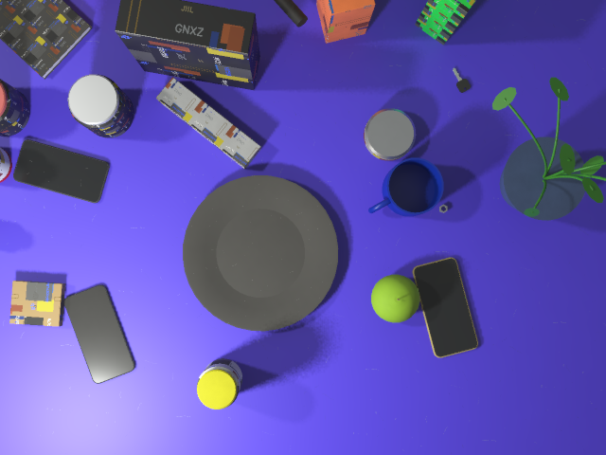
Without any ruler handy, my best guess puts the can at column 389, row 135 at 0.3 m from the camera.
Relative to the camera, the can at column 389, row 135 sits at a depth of 1.7 m.
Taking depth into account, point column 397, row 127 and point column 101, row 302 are 0.6 m apart.
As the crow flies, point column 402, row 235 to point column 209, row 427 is 0.5 m.
